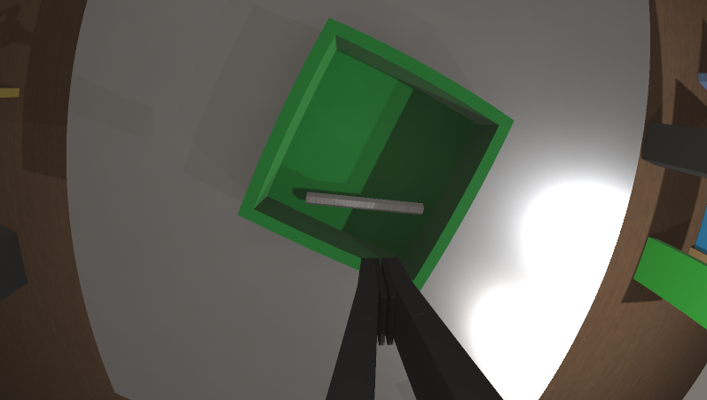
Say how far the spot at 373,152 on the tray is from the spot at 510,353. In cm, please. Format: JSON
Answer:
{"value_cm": 23.8}
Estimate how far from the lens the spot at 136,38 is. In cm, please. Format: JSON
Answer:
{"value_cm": 18.2}
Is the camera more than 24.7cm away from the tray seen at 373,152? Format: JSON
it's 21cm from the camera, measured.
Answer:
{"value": false}
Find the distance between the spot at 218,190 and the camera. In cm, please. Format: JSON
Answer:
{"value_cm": 21.7}
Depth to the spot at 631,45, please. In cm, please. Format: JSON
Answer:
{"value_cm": 18.9}
